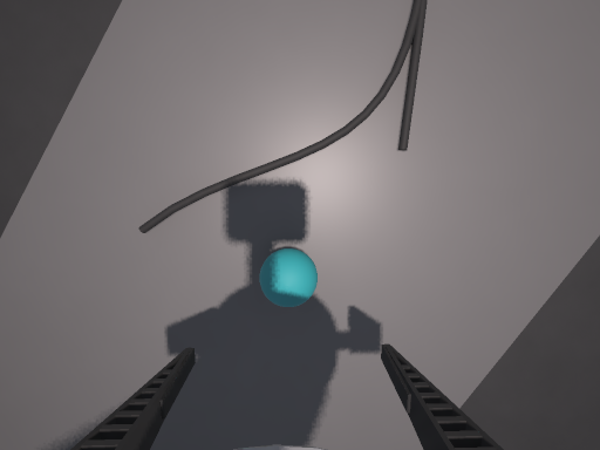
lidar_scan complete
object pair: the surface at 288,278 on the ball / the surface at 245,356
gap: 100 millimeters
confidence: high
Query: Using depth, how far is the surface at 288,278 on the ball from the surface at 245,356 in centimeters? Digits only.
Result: 10
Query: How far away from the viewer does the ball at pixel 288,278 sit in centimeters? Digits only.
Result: 17.9
